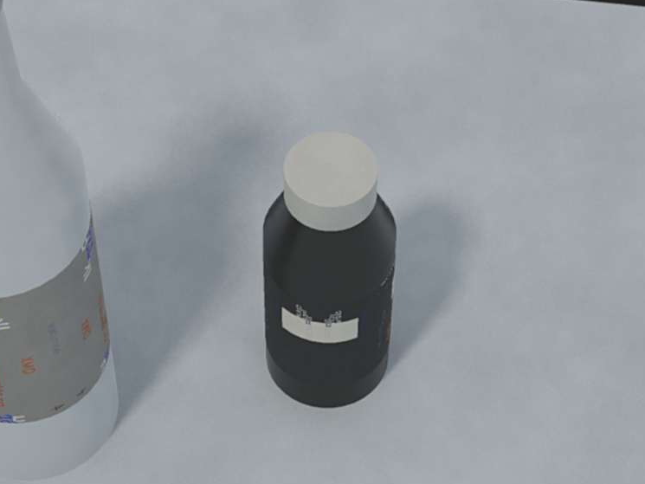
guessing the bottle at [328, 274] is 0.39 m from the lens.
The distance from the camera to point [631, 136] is 0.785 m.
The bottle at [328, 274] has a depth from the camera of 0.647 m.
